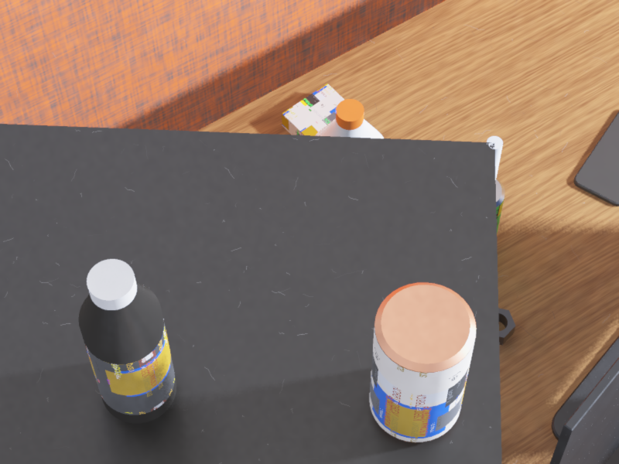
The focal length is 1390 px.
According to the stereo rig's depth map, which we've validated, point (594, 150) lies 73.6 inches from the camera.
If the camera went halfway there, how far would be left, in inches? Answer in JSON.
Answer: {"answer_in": 36.8}
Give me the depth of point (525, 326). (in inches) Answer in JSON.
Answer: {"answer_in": 68.5}
